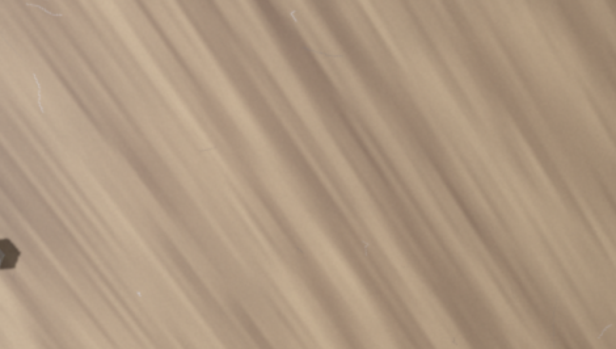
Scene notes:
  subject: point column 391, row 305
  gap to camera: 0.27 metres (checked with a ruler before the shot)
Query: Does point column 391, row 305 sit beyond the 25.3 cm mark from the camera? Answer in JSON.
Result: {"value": true}
